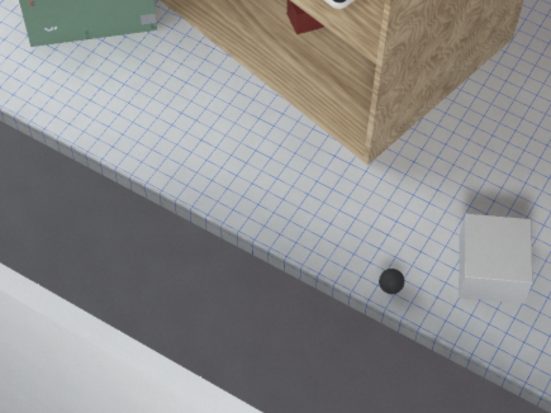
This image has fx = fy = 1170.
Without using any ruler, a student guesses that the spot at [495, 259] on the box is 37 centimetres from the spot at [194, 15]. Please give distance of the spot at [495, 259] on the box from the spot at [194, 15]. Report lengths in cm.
around 50.9 centimetres

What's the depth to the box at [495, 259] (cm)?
around 125.5 centimetres

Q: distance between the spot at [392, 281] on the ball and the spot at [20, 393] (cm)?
around 40.6 centimetres

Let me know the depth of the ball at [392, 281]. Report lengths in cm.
around 126.4 centimetres

